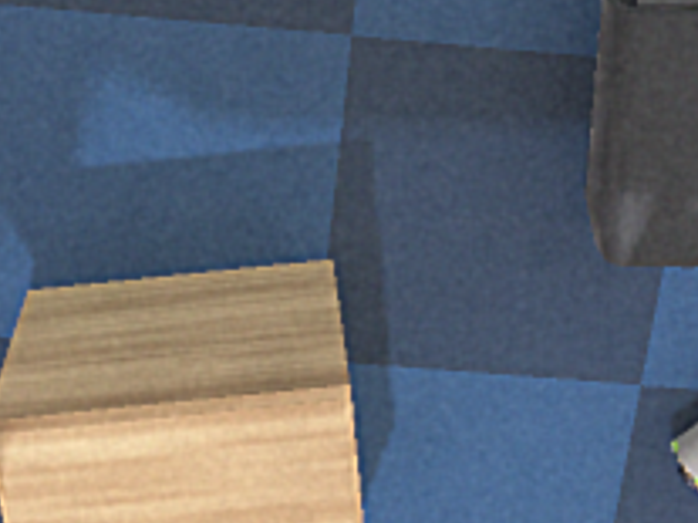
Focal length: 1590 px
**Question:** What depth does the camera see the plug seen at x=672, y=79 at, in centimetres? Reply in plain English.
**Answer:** The camera is separated from the plug seen at x=672, y=79 by 19 centimetres.

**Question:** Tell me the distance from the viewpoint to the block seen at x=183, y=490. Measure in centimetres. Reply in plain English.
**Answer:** Along the camera's viewing axis, the block seen at x=183, y=490 is 18 centimetres out.

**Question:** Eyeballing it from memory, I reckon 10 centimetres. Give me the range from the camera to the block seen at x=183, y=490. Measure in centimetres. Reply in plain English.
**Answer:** Seen from the camera, the block seen at x=183, y=490 lies at a depth of 18 centimetres.

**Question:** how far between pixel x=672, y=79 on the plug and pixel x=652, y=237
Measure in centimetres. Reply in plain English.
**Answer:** The straight-line distance between pixel x=672, y=79 on the plug and pixel x=652, y=237 is 2 centimetres.

